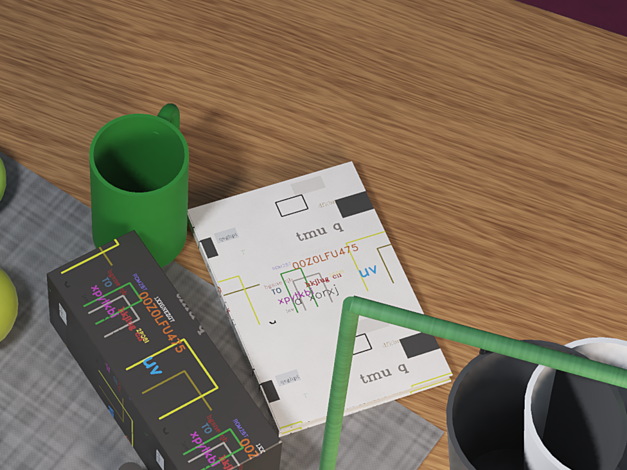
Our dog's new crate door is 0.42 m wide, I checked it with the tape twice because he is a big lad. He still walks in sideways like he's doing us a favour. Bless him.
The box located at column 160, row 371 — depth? Roughly 1.57 m from the viewpoint.
